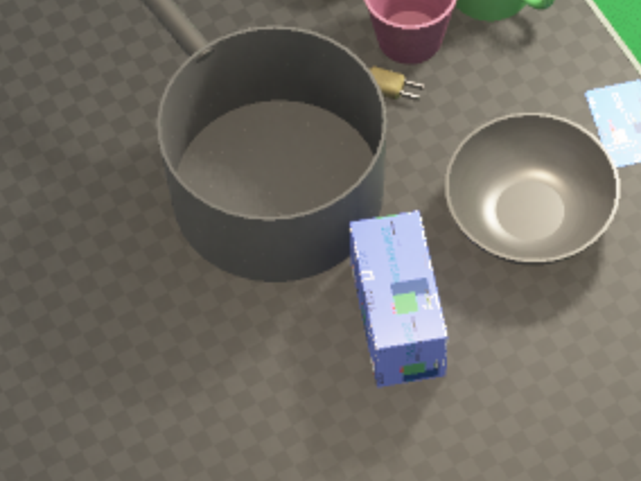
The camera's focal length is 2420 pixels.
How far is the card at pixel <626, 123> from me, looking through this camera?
Roughly 2.24 meters.
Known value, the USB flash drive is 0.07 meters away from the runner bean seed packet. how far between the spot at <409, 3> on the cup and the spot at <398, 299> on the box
Roughly 0.36 meters.
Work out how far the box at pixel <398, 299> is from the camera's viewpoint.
Roughly 2.07 meters.
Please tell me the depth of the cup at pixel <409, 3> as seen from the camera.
Roughly 2.3 meters.
